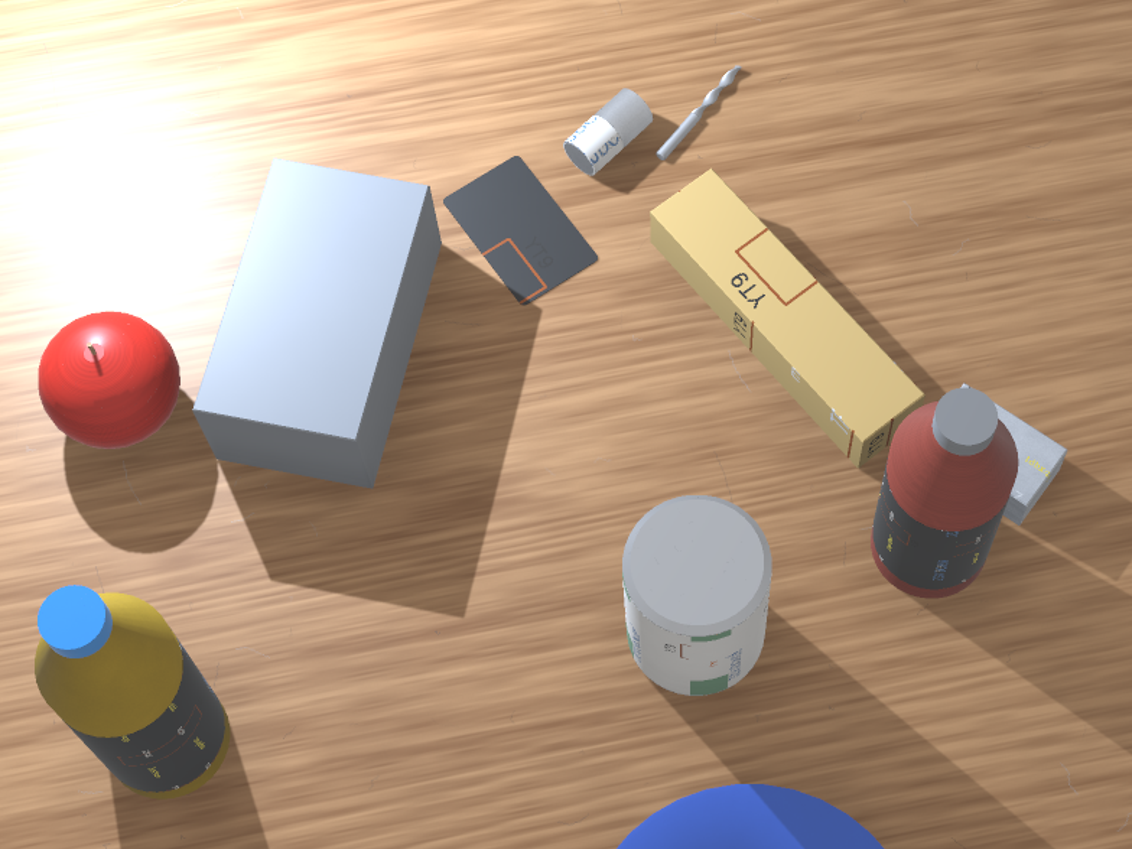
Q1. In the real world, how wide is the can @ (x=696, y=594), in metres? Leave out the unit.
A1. 0.071

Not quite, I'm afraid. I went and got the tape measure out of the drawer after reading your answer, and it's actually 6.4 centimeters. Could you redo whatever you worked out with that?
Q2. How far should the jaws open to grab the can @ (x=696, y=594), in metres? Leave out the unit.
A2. 0.064

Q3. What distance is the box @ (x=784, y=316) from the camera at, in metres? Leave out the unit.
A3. 1.095

